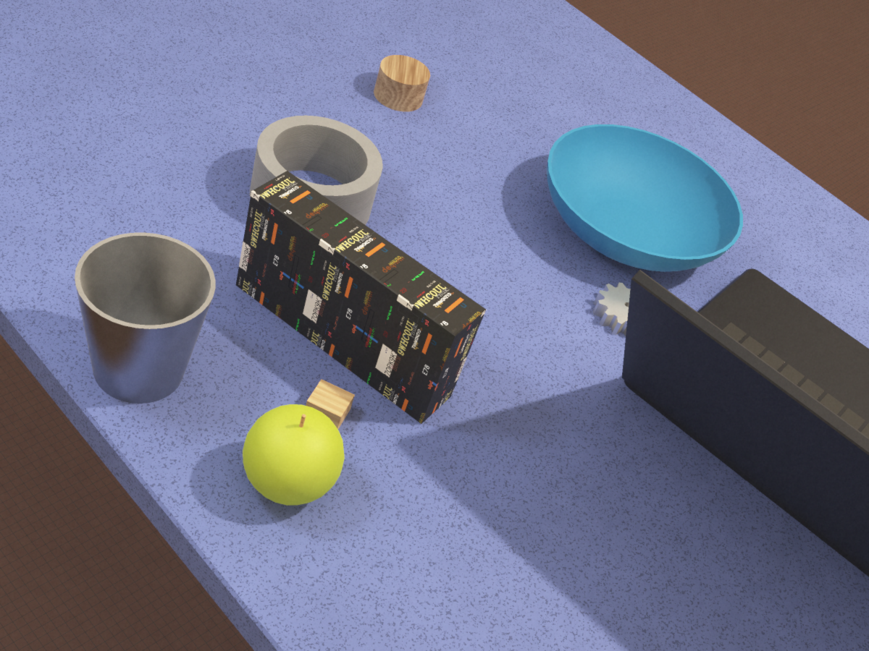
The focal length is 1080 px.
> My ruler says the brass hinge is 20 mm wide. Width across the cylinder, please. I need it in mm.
47 mm
